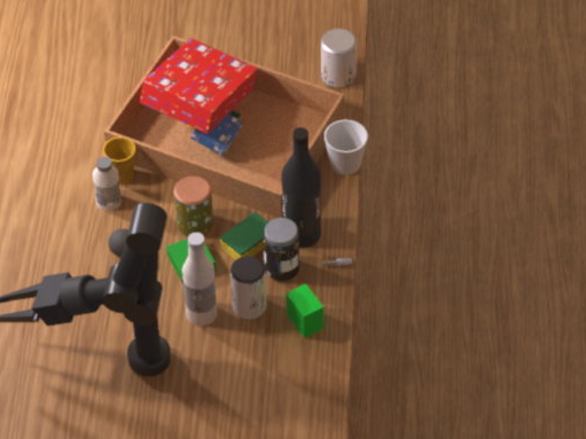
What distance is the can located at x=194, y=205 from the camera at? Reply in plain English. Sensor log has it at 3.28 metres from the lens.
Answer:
Relative to the camera, the can located at x=194, y=205 sits at a depth of 3.28 metres.
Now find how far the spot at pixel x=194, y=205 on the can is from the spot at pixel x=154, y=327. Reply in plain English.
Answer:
In the real scene, the spot at pixel x=194, y=205 on the can and the spot at pixel x=154, y=327 are separated by 0.25 metres, point to point.
